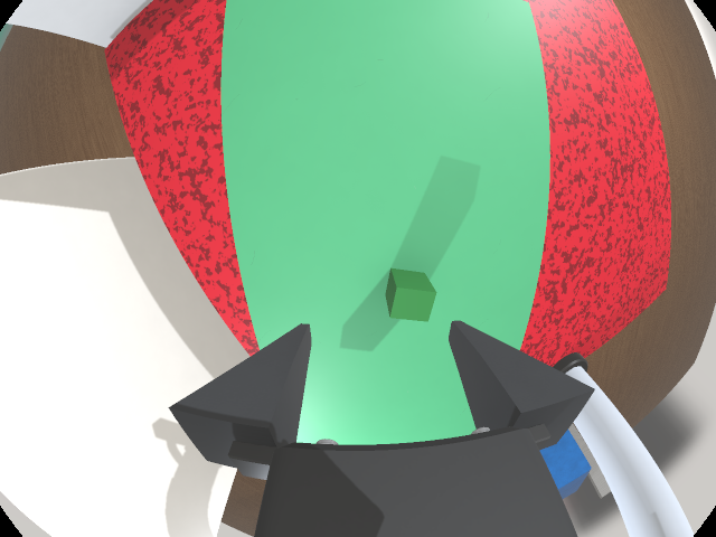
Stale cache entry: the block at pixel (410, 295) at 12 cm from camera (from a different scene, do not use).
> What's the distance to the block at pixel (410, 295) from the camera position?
The block at pixel (410, 295) sits about 22.5 cm away.
